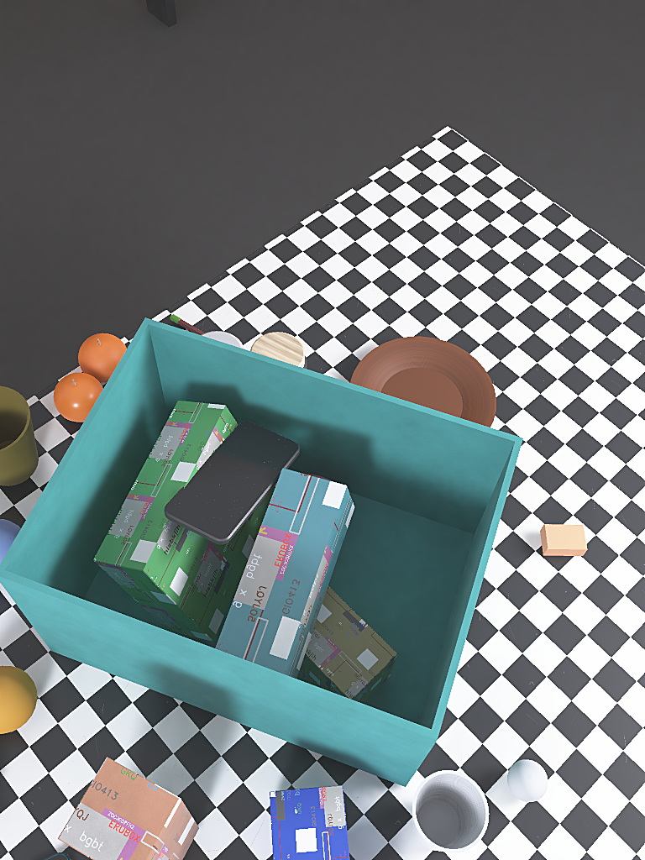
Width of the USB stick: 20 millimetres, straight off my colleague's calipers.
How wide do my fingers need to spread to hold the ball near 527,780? Approximately 38 millimetres.
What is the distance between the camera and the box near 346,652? Approximately 891 millimetres.
